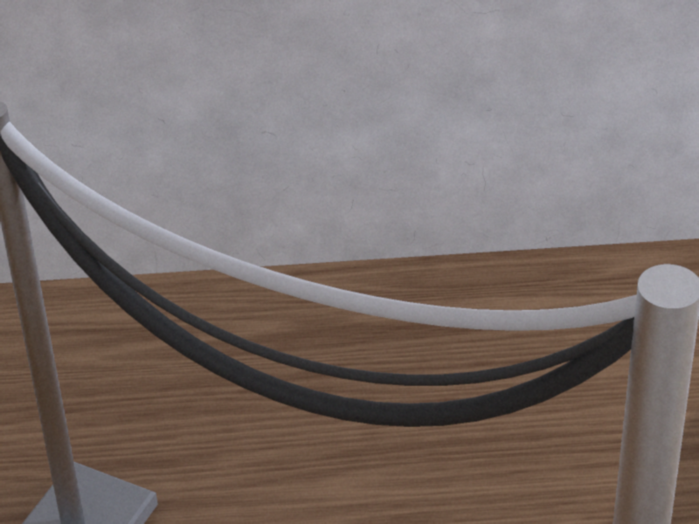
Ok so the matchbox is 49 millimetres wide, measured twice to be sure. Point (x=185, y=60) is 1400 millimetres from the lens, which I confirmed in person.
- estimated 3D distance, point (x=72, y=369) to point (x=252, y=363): 115 millimetres
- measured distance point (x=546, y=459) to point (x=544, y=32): 363 millimetres
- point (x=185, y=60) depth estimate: 1400 millimetres
